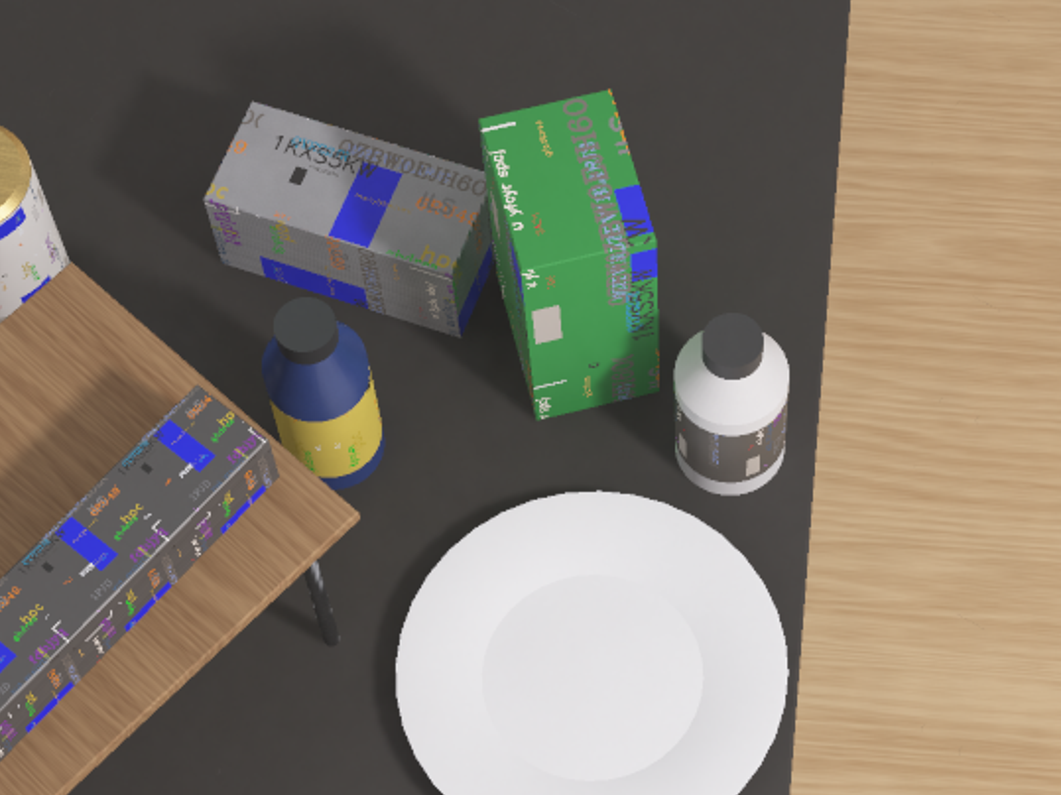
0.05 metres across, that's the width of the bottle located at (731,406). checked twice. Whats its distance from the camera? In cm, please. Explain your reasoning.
Actual span ≈ 5.0 cm (your figure)
Endpoints: (676, 404), (786, 404)
Span in the image = 786 - 676 = 110 px
Focal length ≈ 2910 px
Distance from the camera = focal length × actual span / span in the image = 2910 × 5.0 / 110 = 132.3 cm
